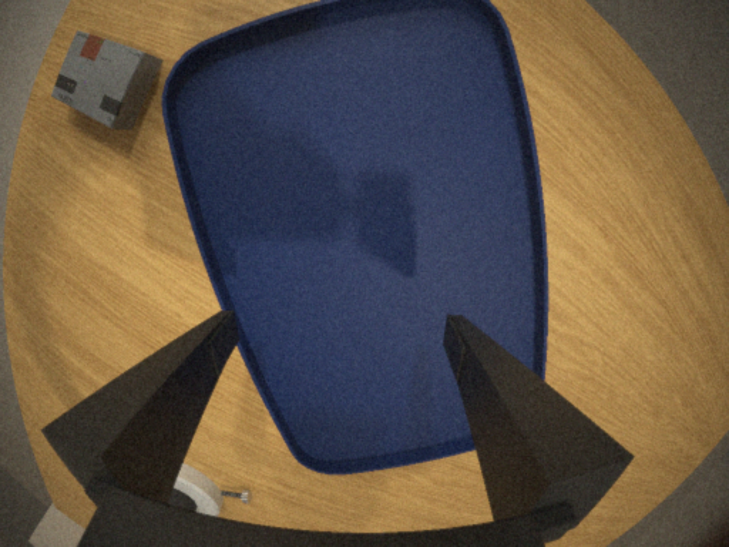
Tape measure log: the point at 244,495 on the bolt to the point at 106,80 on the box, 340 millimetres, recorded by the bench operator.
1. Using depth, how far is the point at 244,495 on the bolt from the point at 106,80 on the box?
340 millimetres
